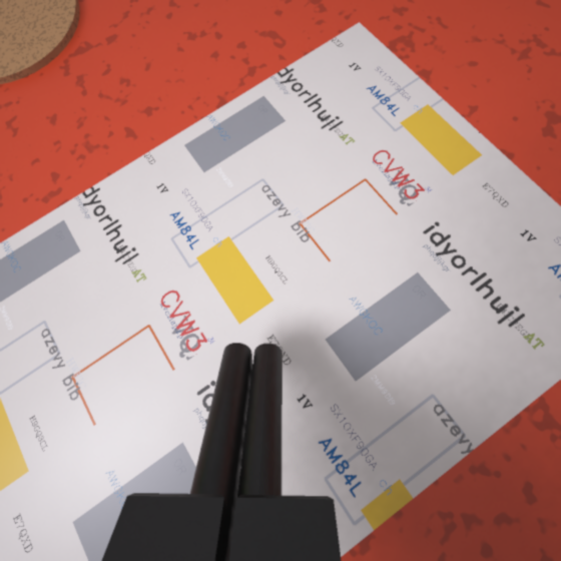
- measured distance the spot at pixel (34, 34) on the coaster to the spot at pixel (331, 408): 28.7cm
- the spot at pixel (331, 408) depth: 12.8cm
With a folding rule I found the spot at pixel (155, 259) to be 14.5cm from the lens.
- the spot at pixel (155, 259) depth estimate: 14.5cm
